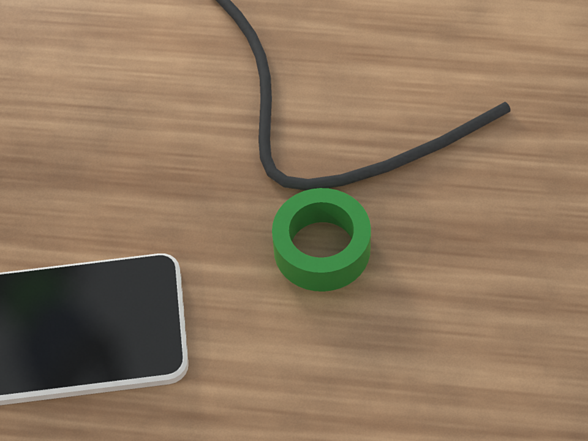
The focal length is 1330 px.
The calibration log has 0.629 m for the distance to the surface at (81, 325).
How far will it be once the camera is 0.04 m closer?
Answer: 0.589 m
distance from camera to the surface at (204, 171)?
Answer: 0.683 m
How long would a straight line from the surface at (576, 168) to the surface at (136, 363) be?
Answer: 0.243 m
